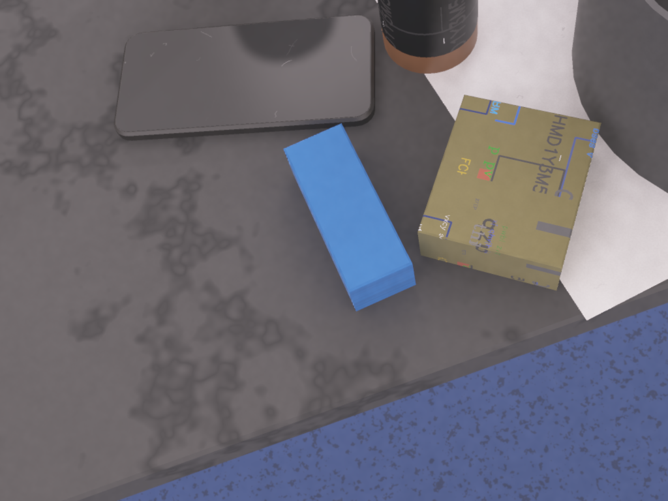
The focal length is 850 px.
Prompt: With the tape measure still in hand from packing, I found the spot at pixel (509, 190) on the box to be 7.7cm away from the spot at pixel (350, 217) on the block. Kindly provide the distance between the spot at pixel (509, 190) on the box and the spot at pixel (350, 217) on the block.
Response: 7.7cm.

